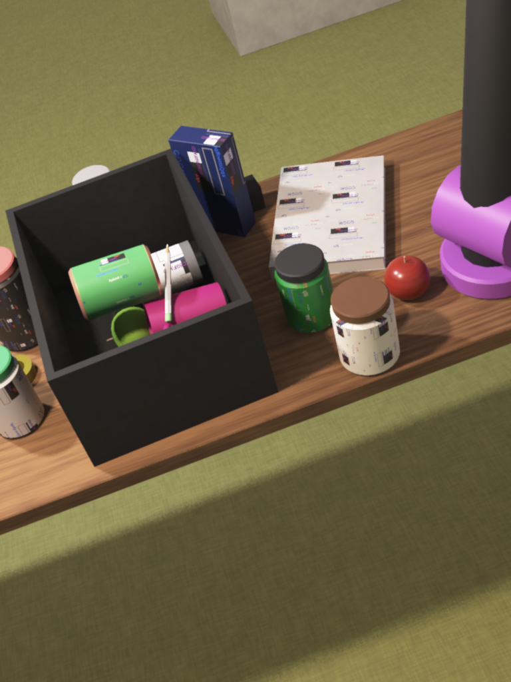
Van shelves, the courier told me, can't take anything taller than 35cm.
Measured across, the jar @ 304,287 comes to 7cm.
